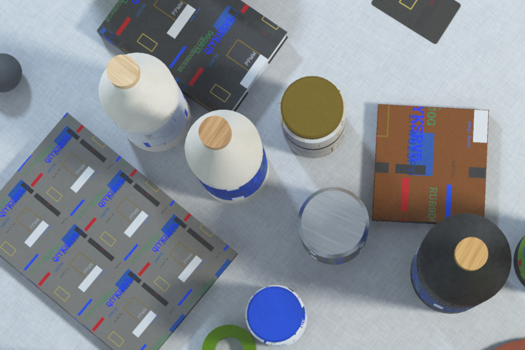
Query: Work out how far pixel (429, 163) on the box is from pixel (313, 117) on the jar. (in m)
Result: 0.18
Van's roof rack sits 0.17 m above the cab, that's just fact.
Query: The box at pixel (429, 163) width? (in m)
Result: 0.12
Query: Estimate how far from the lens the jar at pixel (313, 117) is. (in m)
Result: 1.77
